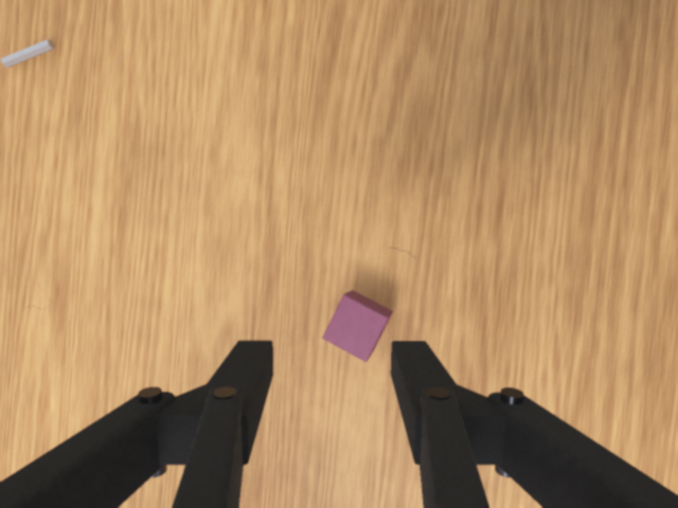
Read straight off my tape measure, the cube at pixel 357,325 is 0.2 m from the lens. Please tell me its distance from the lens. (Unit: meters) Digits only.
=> 0.2
